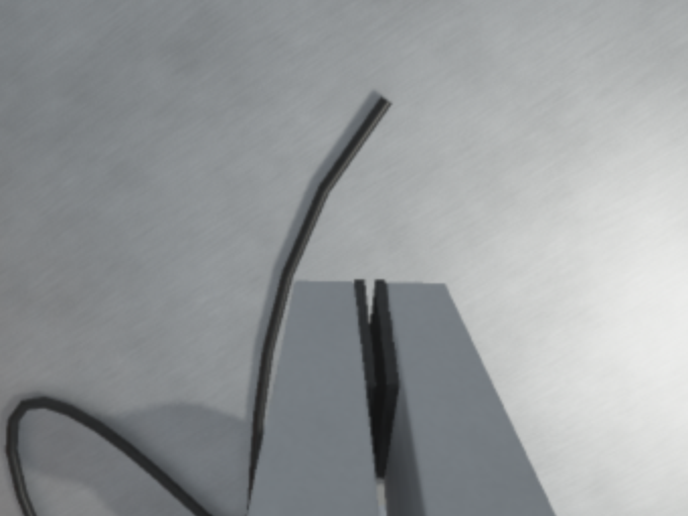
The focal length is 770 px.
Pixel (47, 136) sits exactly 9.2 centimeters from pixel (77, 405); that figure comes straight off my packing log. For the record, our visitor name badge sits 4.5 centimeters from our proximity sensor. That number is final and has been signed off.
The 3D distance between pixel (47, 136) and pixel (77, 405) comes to 9.2 centimeters.
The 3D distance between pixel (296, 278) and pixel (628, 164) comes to 10.7 centimeters.
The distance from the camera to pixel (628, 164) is 24.2 centimeters.
